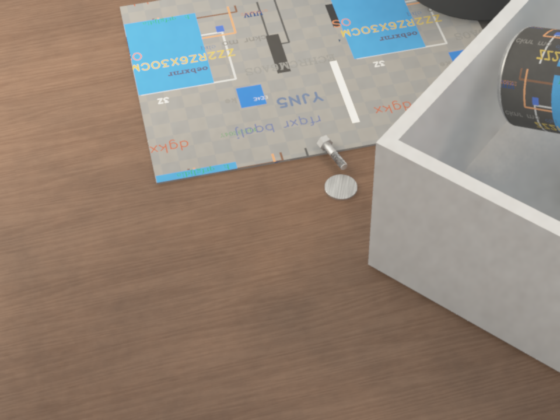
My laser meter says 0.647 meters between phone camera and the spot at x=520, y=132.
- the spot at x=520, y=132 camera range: 0.647 meters.
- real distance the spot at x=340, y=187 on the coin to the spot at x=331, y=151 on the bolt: 0.023 meters.
